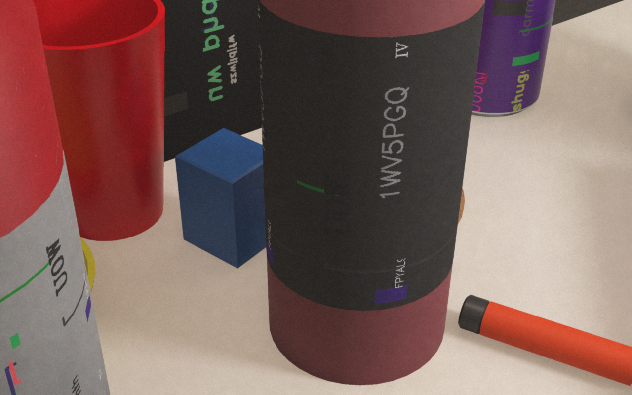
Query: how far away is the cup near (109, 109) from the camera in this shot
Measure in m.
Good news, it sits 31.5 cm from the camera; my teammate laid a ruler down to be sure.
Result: 0.315 m.
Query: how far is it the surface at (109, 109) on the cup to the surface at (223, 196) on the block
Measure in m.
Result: 0.052 m.
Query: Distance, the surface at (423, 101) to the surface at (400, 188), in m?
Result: 0.027 m.
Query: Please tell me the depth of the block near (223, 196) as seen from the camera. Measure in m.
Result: 0.324 m.
